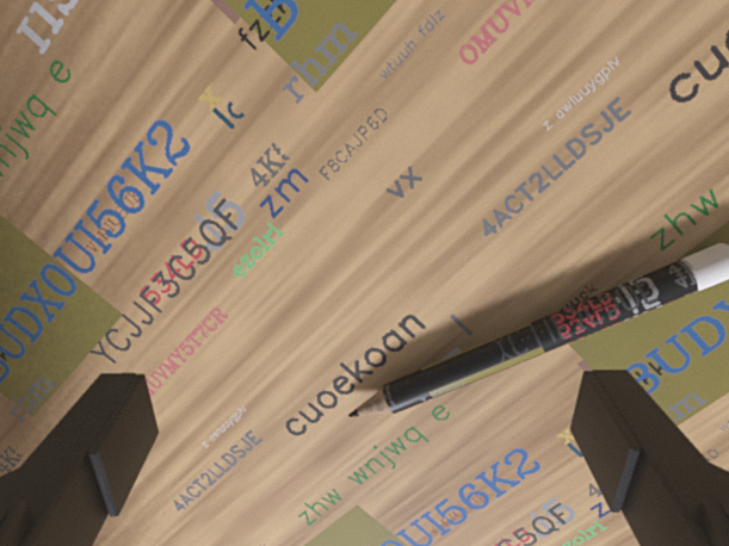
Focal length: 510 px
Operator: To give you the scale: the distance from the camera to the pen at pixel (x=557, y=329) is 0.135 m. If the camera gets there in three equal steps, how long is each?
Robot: 0.045 m
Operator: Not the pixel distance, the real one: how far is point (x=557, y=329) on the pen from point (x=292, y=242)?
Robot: 0.075 m
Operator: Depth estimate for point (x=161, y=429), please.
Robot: 0.167 m
